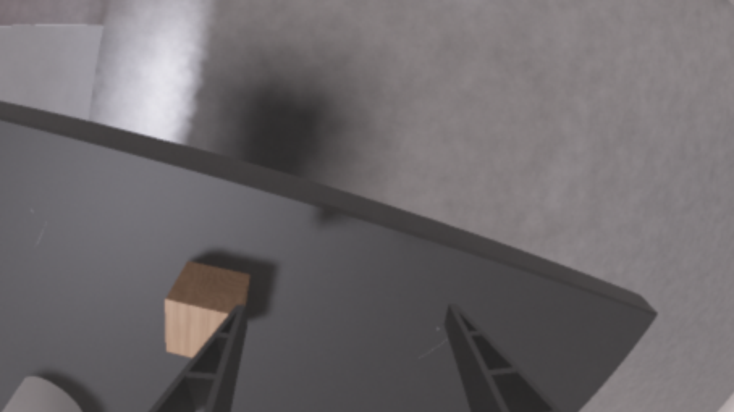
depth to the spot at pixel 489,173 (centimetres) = 113.9
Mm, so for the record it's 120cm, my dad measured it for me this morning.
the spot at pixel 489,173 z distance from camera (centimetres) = 120
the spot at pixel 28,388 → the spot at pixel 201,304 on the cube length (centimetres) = 23.5
